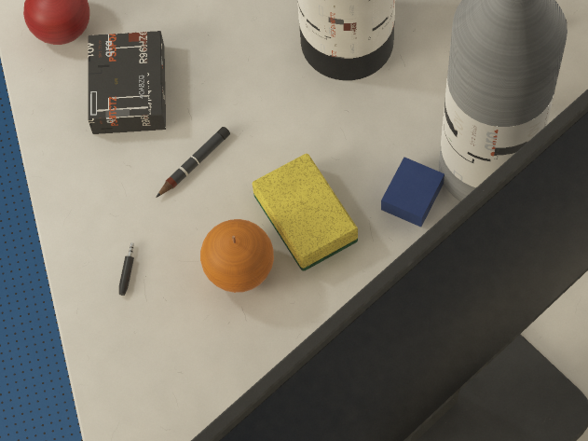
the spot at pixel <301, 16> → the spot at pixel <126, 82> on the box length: 0.17 meters.
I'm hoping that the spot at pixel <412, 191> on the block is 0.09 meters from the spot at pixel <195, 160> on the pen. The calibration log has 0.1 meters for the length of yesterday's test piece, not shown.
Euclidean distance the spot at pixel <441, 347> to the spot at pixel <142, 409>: 0.34 meters.
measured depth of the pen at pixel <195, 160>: 1.36 meters.
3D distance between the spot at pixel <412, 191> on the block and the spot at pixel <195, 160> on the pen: 0.2 meters.
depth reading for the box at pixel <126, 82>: 1.37 meters.
